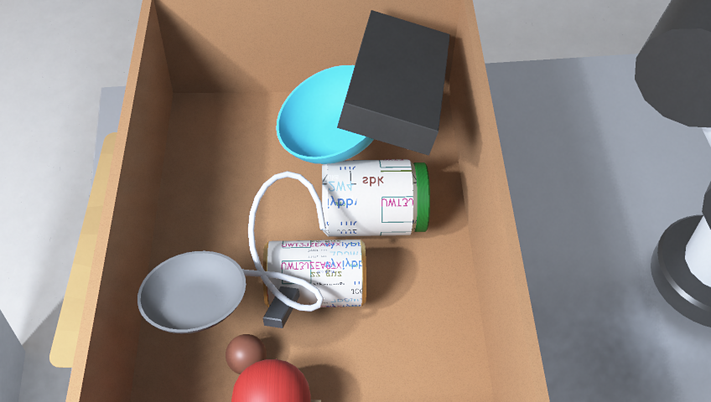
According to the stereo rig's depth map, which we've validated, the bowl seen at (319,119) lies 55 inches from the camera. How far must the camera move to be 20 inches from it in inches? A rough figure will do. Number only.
35
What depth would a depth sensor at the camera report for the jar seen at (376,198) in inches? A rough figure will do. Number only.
51
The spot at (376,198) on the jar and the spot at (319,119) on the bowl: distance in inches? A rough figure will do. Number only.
8
